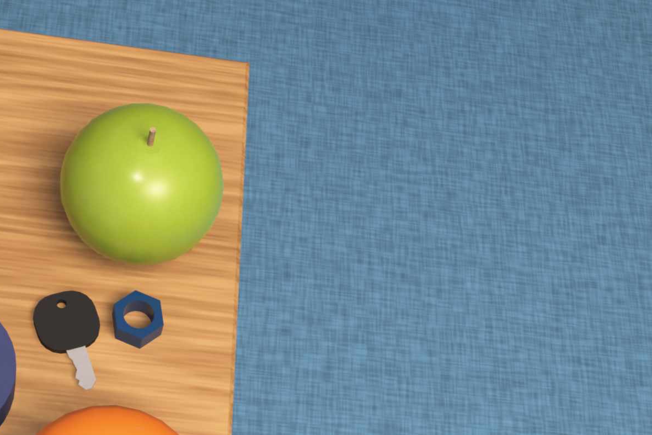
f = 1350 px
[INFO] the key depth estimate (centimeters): 55
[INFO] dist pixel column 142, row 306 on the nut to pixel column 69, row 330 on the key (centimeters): 3
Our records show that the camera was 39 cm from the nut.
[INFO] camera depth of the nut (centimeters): 39
